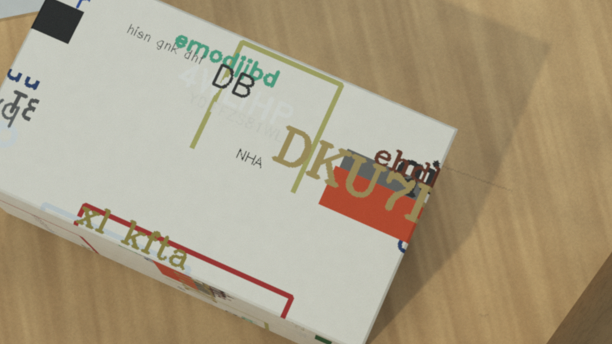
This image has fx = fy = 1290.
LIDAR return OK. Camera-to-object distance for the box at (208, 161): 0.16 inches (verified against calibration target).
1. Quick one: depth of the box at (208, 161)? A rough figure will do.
That 0.16 inches doesn't fit this picture. I'd estimate 15 inches.
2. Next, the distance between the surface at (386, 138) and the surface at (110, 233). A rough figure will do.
3 inches
